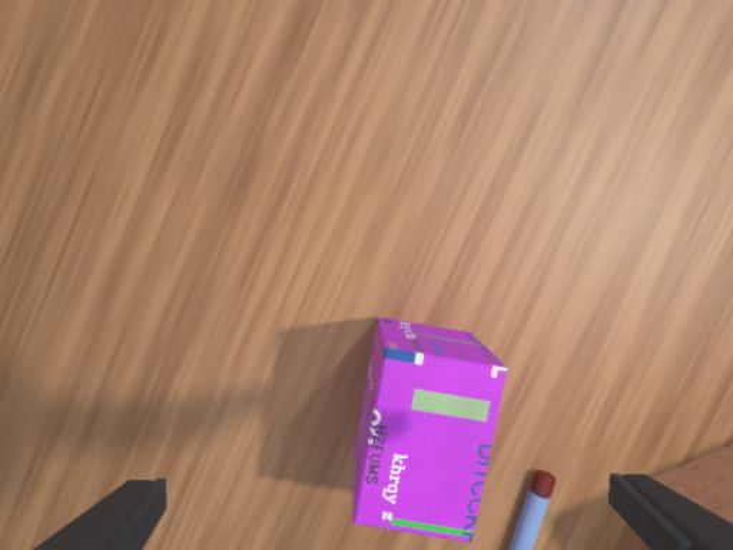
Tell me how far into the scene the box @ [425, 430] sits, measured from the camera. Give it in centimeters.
19
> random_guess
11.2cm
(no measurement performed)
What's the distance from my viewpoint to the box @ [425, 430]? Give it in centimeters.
19
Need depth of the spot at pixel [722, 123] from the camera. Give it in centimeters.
24.4
